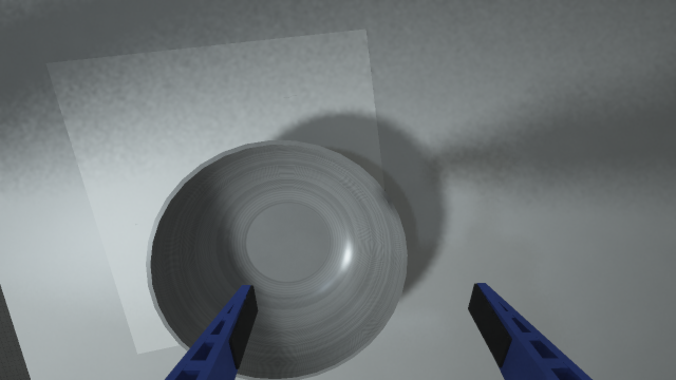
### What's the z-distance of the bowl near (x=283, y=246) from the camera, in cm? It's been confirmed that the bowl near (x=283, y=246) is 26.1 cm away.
26.1 centimeters.

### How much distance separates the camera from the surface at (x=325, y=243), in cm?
26.6 centimeters.

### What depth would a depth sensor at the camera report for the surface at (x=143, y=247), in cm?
24.9 centimeters.

